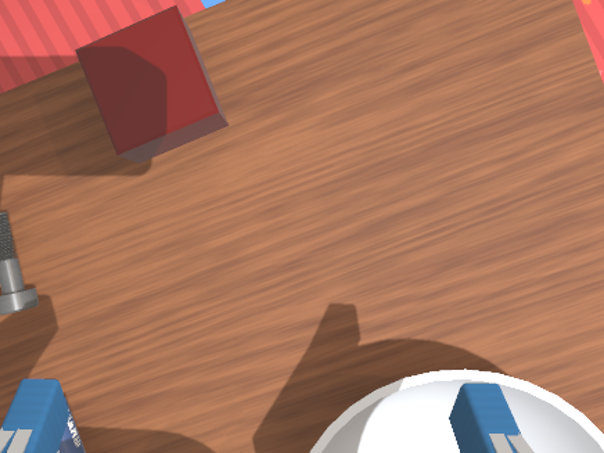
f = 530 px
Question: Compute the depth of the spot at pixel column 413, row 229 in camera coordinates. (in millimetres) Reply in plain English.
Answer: The spot at pixel column 413, row 229 sits about 199 mm away.

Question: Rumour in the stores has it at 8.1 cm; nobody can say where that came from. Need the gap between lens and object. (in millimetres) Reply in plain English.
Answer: I'd estimate 199 mm.

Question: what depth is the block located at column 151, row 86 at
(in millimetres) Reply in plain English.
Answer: Around 170 mm.

